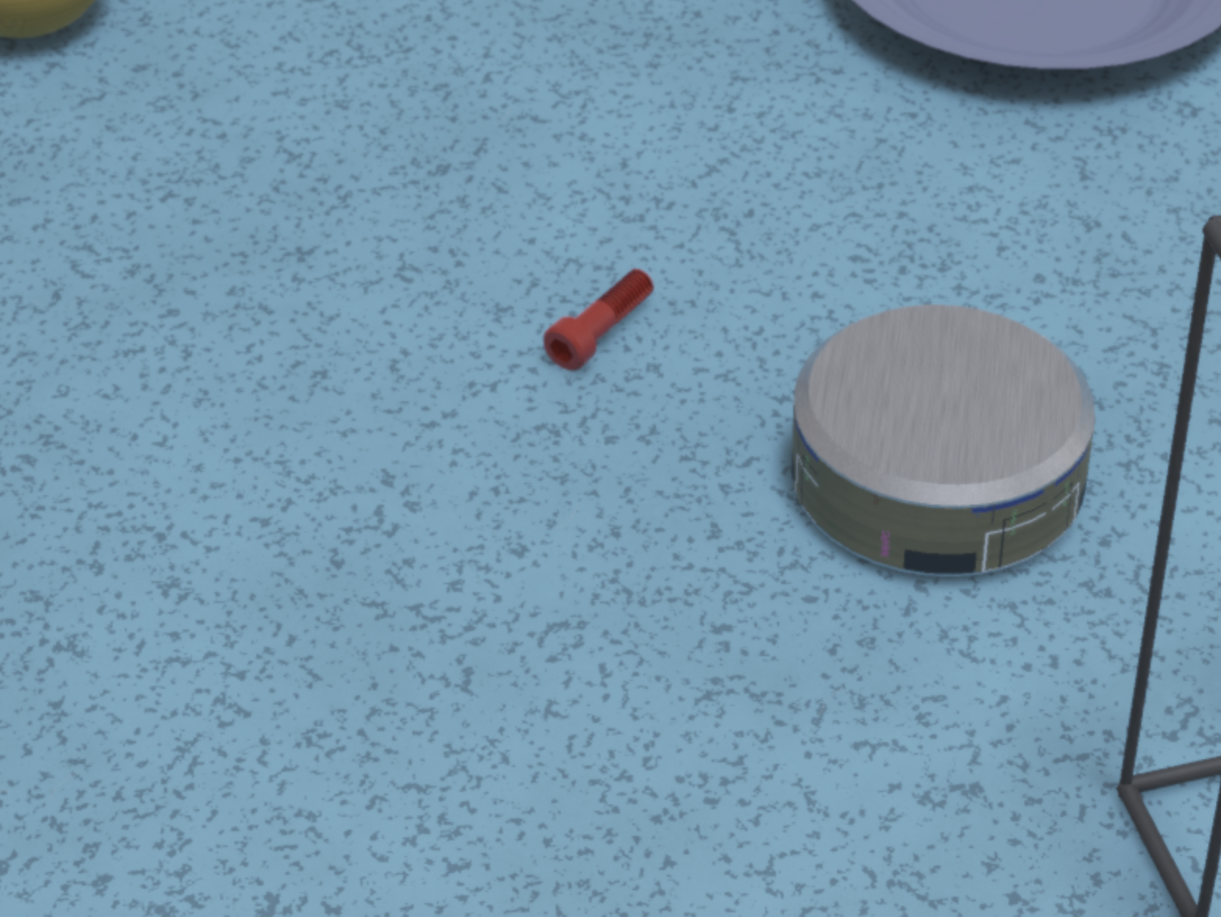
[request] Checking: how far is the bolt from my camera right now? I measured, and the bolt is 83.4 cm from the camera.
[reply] 83.4 cm.
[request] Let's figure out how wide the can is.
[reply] ~8.3 cm.
